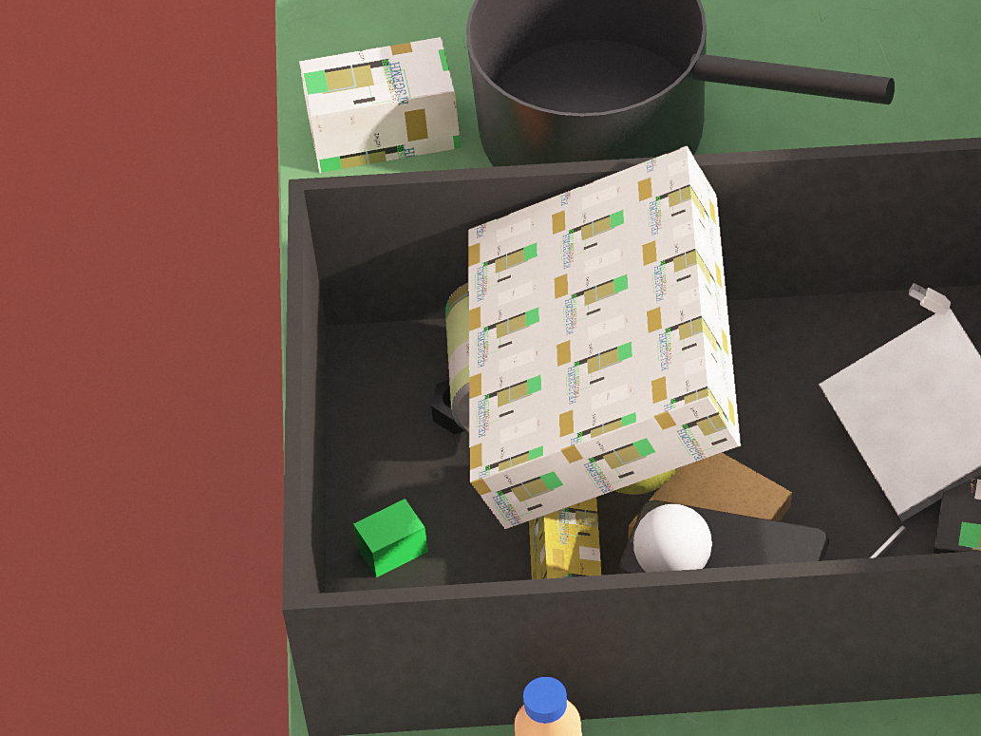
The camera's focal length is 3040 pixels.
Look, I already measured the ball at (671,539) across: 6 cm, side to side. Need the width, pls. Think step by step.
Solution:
Physical size = 6.0 cm (as stated)
So the width is 6.0 cm.
